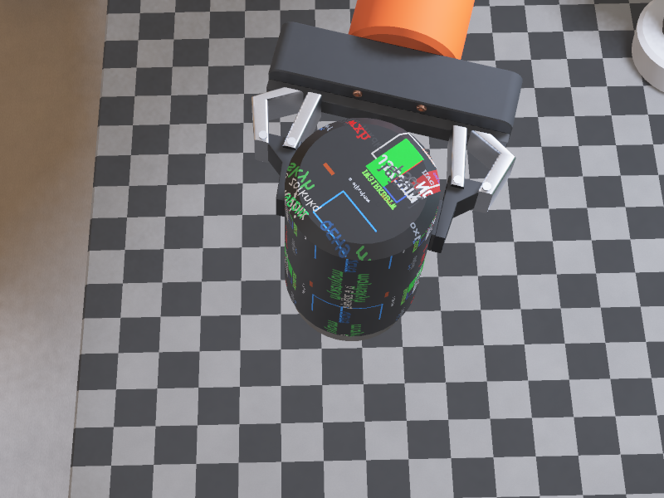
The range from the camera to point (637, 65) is 1239 mm.
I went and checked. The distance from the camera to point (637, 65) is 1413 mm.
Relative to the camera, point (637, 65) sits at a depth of 1413 mm.
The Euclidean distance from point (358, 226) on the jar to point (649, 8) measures 728 mm.
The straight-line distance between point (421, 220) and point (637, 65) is 696 mm.
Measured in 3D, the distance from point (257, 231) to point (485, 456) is 291 mm.
